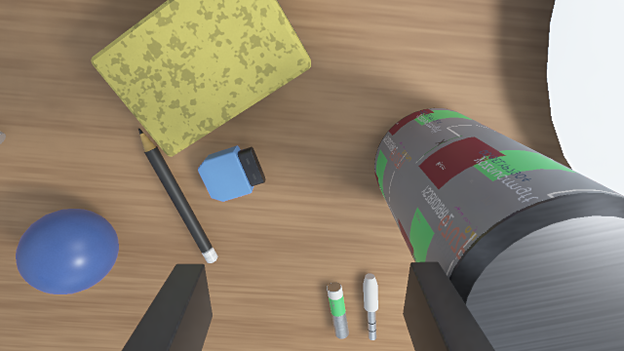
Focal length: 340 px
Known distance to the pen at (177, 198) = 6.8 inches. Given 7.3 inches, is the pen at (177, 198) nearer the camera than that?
yes
